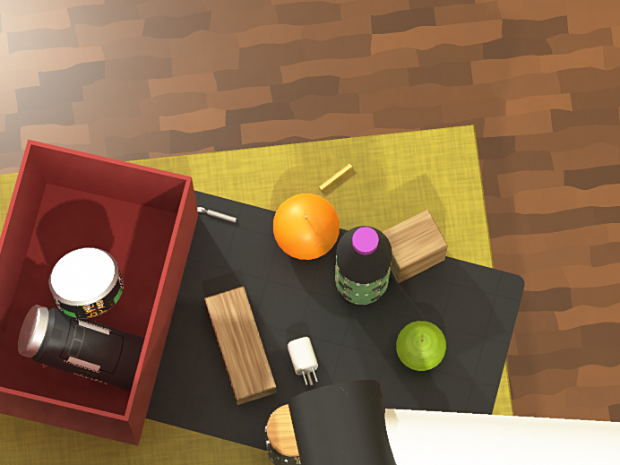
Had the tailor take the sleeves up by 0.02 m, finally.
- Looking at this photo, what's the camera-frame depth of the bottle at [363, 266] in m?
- 2.7 m
